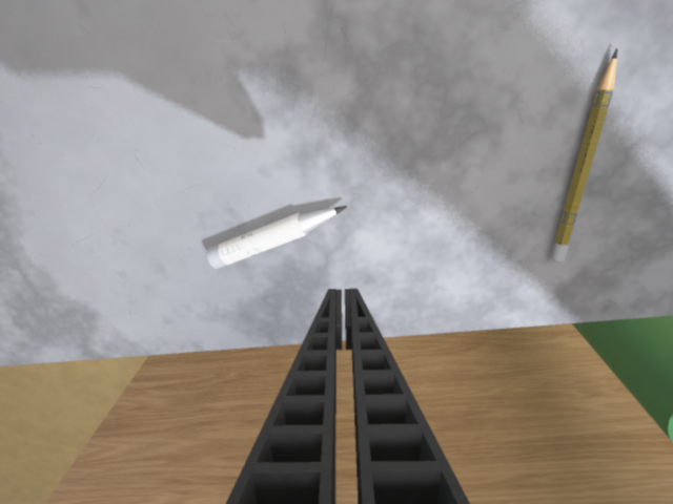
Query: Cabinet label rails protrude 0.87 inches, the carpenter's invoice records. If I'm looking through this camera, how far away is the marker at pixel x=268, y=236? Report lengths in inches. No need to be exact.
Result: 9 inches.
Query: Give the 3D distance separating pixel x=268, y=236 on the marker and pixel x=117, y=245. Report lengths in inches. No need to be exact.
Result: 4 inches.
